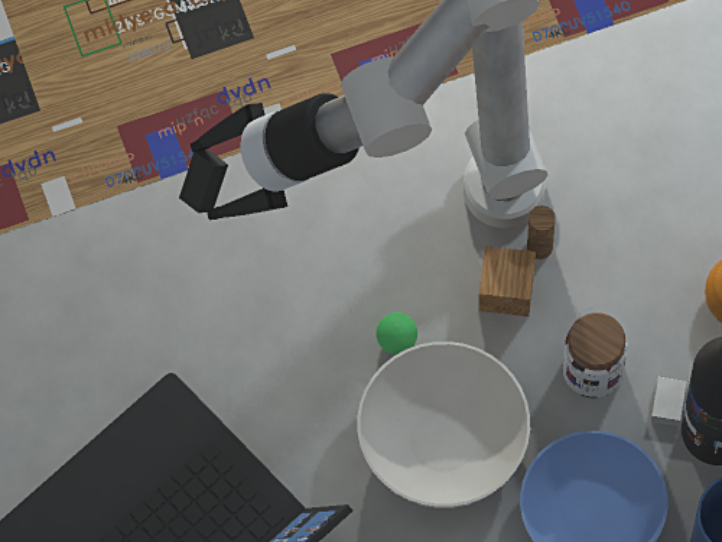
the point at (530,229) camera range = 4.17 meters
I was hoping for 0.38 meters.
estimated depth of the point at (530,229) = 4.17 meters
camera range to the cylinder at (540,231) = 4.16 meters
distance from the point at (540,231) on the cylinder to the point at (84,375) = 0.49 meters
